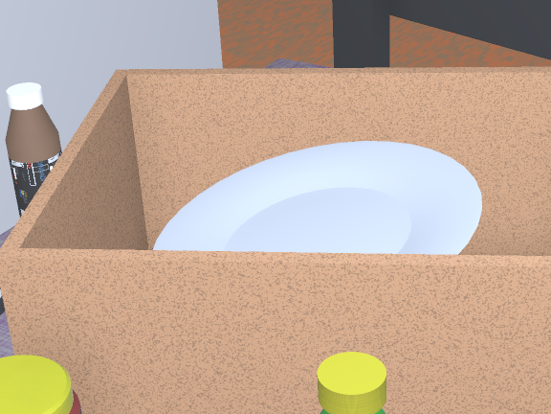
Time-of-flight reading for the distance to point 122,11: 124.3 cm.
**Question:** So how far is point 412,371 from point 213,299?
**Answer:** The segment joining point 412,371 and point 213,299 has a length of 12.7 cm.

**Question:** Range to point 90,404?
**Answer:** The camera is separated from point 90,404 by 68.6 cm.

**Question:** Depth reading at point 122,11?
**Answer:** Point 122,11 is at a depth of 124.3 cm.

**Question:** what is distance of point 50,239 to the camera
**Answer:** The range from the camera to point 50,239 is 70.2 cm.

